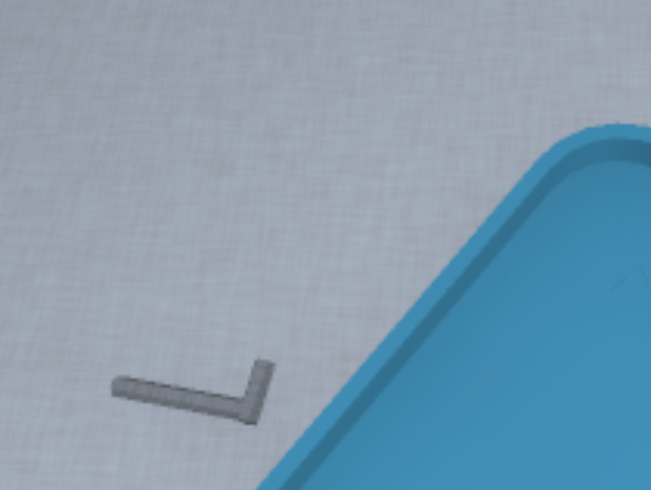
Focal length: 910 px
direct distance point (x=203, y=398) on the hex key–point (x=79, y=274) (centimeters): 6.1
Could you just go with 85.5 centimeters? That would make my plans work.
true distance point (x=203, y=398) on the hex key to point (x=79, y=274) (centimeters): 6.1
